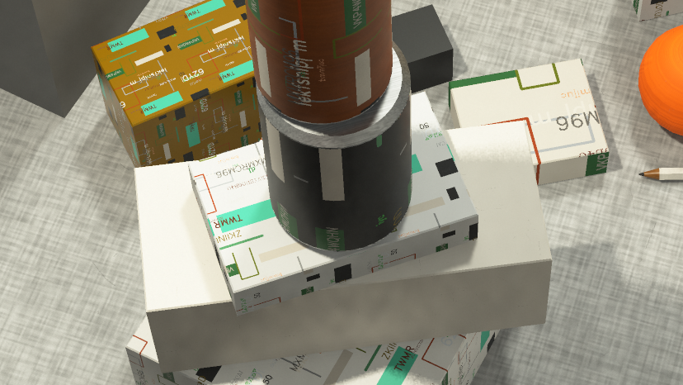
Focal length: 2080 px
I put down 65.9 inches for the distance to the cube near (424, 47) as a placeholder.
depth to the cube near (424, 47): 51.4 inches
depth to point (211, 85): 49.3 inches
